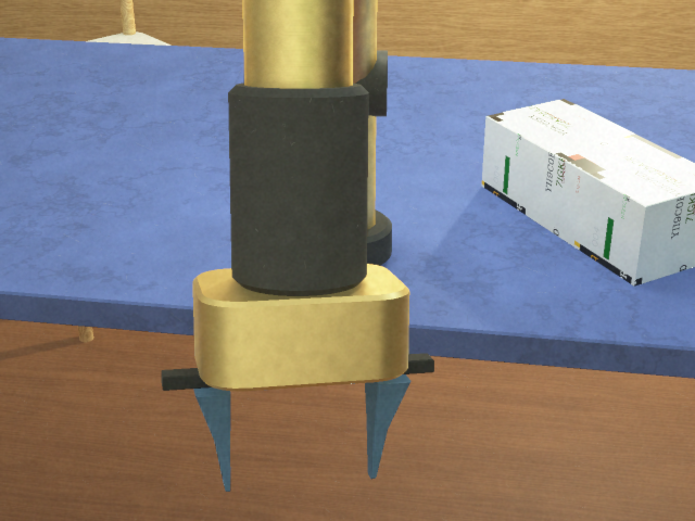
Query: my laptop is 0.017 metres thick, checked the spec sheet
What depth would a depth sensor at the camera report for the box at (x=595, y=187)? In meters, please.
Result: 0.961 metres
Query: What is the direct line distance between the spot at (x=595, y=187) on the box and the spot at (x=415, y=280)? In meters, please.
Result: 0.181 metres
